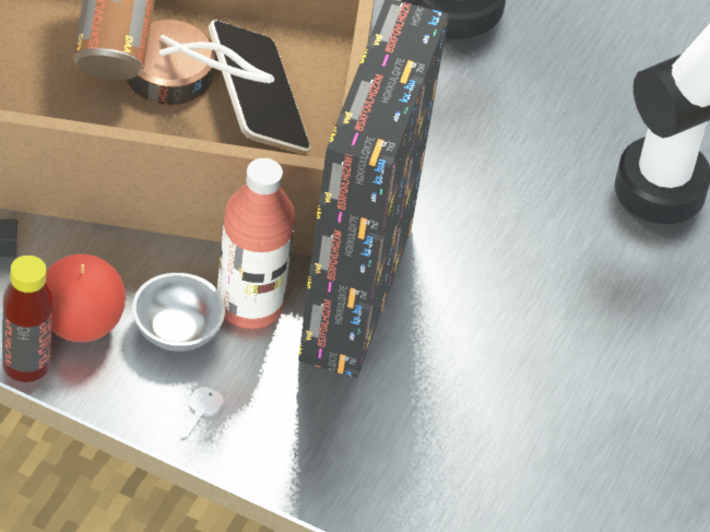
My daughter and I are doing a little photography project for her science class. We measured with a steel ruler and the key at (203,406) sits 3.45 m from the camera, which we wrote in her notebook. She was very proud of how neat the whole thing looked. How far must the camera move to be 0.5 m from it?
2.95 m

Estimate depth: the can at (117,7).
3.64 m

